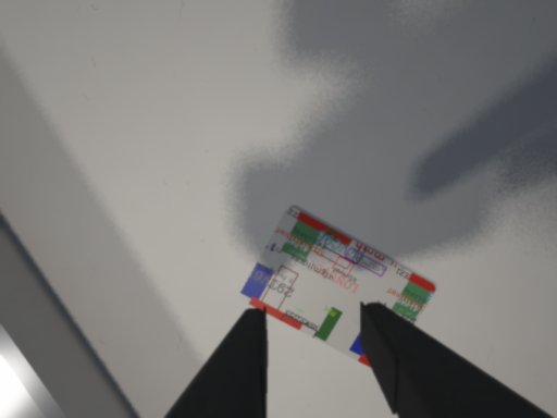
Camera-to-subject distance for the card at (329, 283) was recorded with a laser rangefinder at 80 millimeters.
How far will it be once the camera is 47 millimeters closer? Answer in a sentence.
It works out to 33 millimeters.
